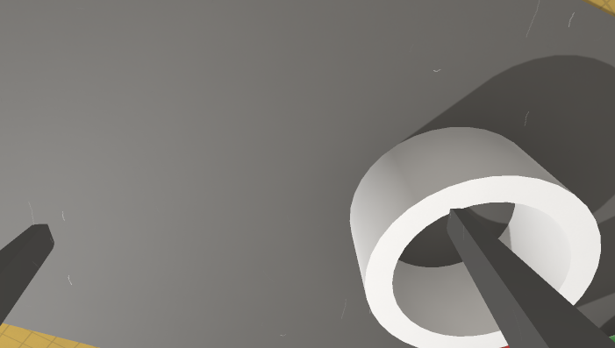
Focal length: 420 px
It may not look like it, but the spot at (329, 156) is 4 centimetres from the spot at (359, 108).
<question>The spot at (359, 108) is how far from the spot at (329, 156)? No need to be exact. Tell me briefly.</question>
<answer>It comes to 4 centimetres.</answer>
